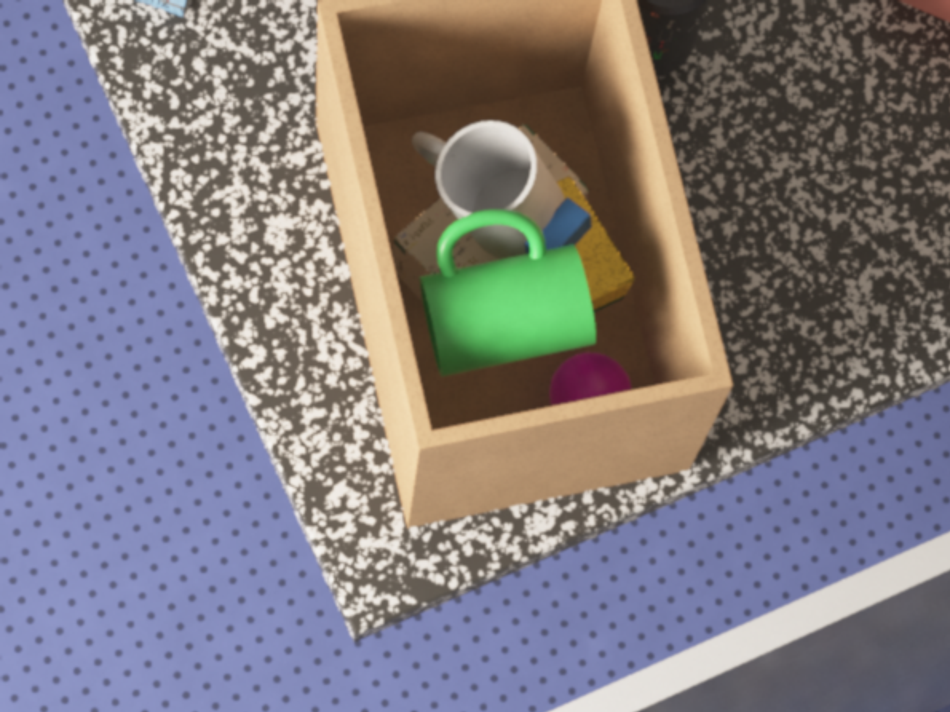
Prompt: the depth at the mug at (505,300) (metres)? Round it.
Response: ~1.9 metres

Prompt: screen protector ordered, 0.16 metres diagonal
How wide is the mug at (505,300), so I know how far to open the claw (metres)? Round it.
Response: ~0.1 metres

